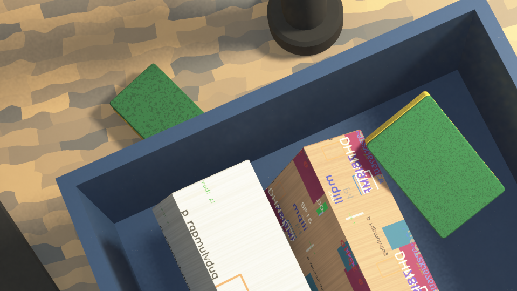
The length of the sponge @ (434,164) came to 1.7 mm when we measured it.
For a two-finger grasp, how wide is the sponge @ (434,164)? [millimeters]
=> 69 mm
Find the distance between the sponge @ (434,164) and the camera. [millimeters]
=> 984 mm
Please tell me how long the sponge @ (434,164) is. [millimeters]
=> It looks closer to 110 mm, so I'd double-check that 1.7 mm.
